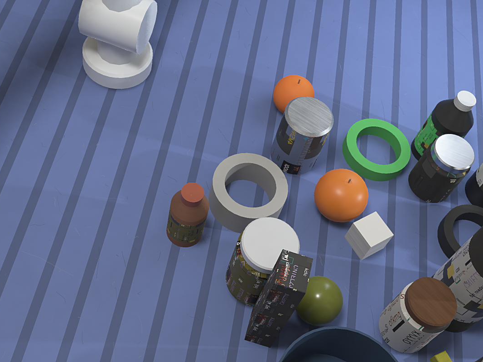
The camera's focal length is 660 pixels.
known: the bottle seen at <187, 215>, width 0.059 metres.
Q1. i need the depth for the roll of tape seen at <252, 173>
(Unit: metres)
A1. 1.2 metres

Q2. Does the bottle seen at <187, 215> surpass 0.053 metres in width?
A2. yes

